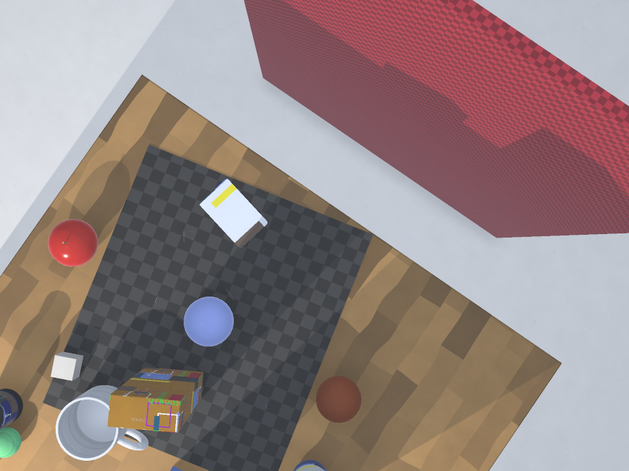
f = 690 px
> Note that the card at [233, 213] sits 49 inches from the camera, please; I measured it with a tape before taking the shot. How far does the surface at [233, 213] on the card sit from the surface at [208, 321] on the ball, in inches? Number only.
8.2
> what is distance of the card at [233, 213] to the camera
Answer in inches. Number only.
49
